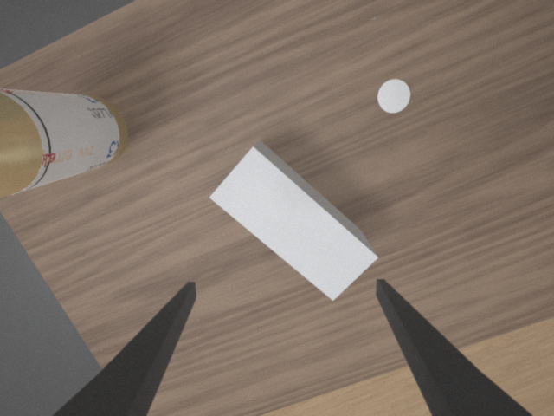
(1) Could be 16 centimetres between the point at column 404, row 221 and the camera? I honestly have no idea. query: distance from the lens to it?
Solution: About 29.8 centimetres
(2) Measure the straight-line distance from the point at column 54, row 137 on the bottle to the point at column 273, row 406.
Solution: About 30.2 centimetres
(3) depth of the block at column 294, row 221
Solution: About 23.9 centimetres
